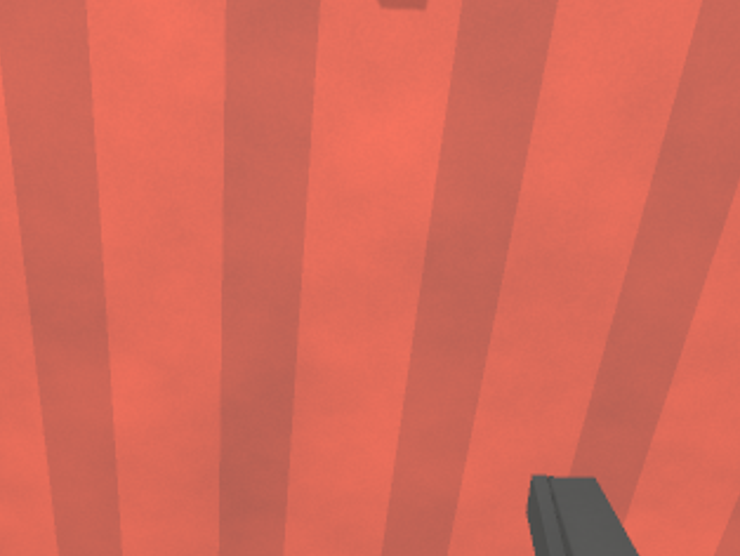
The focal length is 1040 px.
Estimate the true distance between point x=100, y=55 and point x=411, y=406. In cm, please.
About 12.5 cm.
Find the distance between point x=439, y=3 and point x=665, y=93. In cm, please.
About 5.4 cm.
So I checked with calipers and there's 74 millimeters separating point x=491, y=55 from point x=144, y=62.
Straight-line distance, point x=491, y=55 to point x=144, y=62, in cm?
7.4 cm.
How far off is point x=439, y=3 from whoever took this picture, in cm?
About 21.1 cm.
